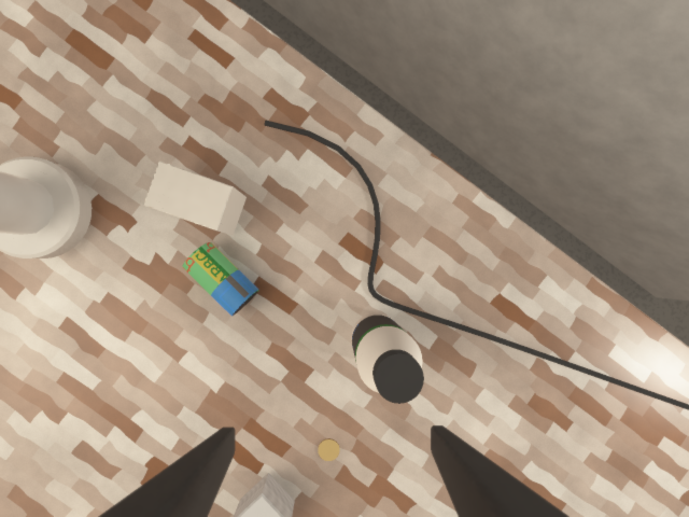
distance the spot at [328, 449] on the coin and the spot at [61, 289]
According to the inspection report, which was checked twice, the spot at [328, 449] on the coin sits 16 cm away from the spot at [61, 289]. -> 16 cm
